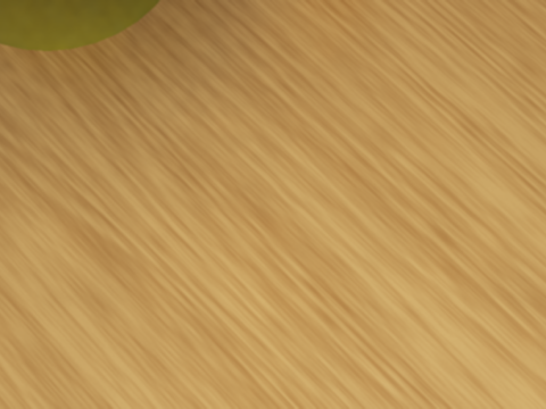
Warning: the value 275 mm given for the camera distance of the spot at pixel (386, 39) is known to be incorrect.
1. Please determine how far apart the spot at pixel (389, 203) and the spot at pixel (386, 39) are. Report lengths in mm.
Approximately 68 mm.
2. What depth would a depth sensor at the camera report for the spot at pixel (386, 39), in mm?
Approximately 228 mm.
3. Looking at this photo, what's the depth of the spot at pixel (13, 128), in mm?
Approximately 225 mm.
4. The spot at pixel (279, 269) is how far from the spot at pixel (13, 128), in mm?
Approximately 114 mm.
